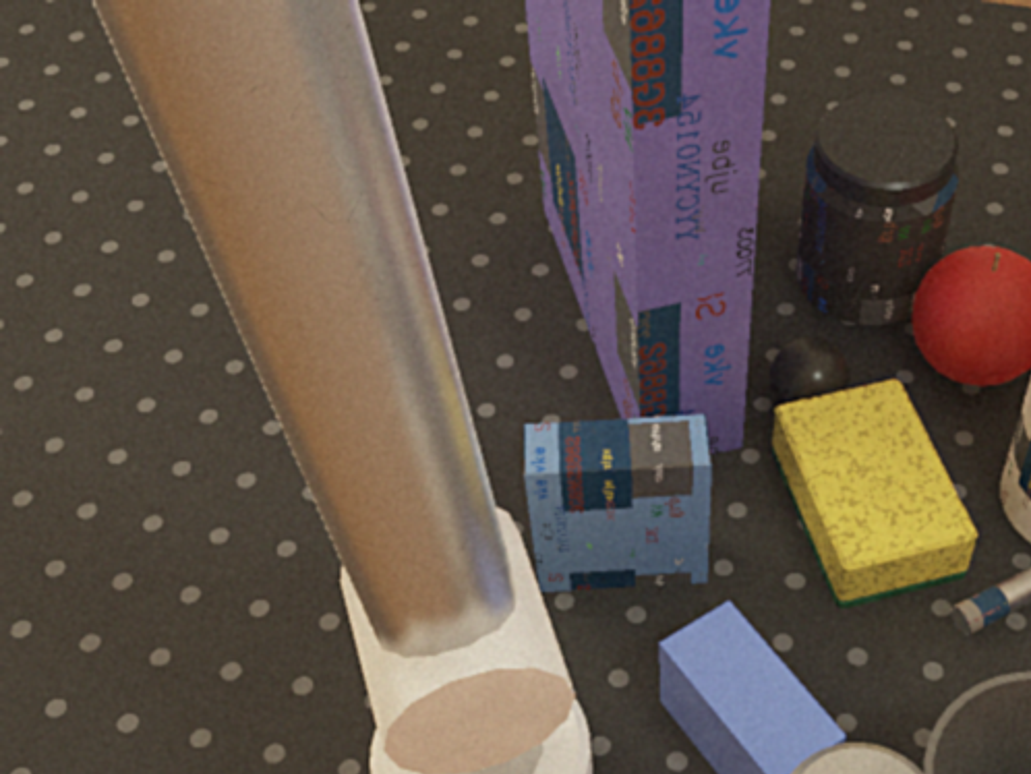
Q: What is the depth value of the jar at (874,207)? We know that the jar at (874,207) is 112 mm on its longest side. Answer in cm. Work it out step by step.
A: Physical size = 11.2 cm (from the question)
Edge pixels: (866, 324), (889, 96)
Size in pixels = √((889 - 866)² + (324 - 96)²) = 229 px
Focal length ≈ 1490 px
Distance from the camera = focal length × physical size / size in pixels = 1490 × 11.2 / 229 = 72.9 cm
